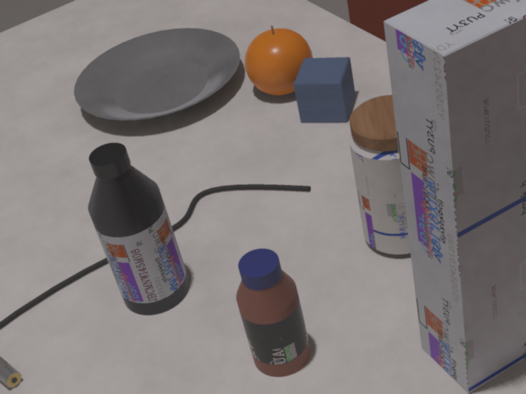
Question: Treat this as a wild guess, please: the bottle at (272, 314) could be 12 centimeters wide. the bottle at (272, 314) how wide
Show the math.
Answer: Depth ≈ 67.7 cm
Edges: (241, 319), (300, 305)
Size in pixels = sqrt((300 - 241)^2 + (319 - 305)^2) = 61 px
Focal length ≈ 920 px
Actual size = depth * size in pixels / focal length = 67.7 * 61 / 920 = 4.5 cm
